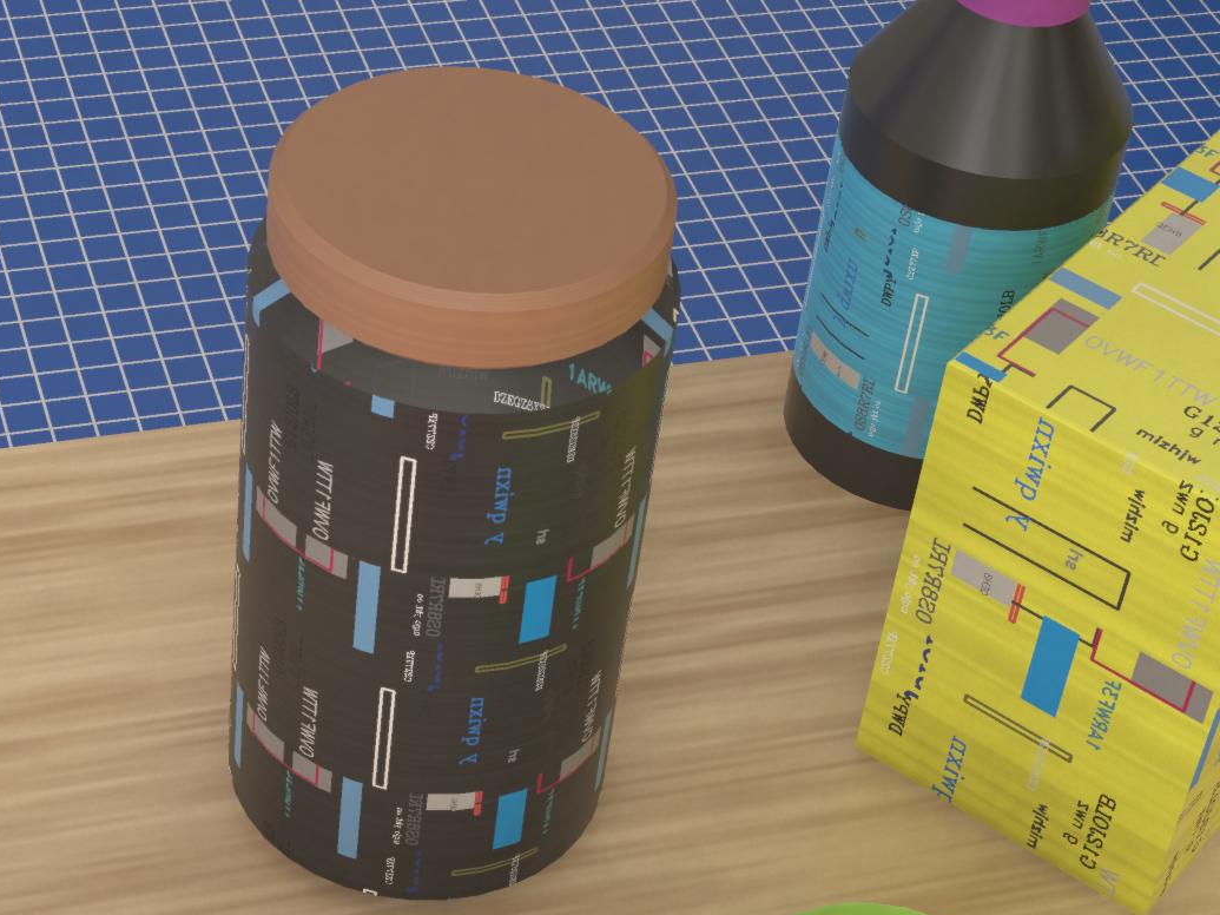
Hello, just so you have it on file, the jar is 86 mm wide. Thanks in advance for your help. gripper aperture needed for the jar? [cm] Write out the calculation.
Physical size = 8.6 cm, as given
So the width is 8.6 cm.
